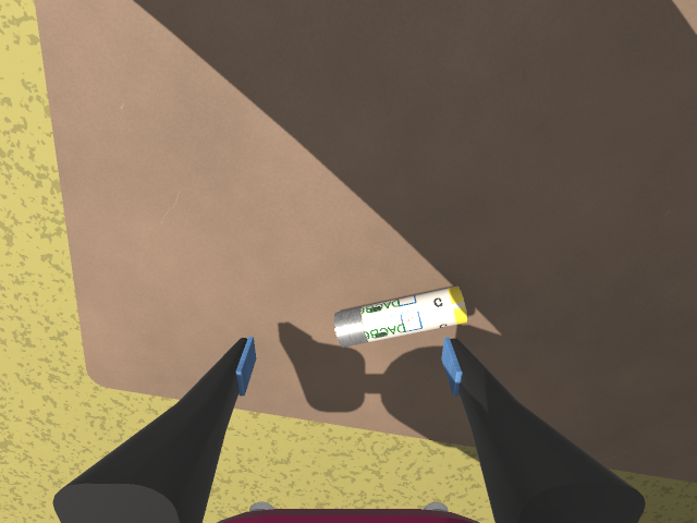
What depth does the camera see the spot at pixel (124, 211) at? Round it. In camera coordinates, the spot at pixel (124, 211) has a depth of 15 cm.
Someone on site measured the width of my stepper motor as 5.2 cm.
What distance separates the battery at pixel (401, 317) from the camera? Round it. The battery at pixel (401, 317) is at a depth of 15 cm.
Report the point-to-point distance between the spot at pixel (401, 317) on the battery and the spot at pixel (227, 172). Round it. The Euclidean distance from the spot at pixel (401, 317) on the battery to the spot at pixel (227, 172) measures 8 cm.
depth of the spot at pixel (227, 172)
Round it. The range from the camera to the spot at pixel (227, 172) is 14 cm.
